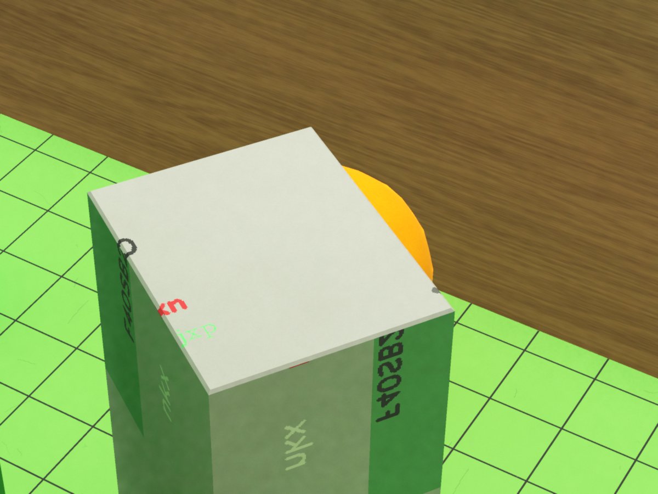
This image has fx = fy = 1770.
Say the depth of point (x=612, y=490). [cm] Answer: 58.4 cm
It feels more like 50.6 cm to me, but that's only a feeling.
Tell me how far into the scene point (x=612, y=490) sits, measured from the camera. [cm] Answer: 58.4 cm
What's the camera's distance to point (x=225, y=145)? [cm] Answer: 87.3 cm
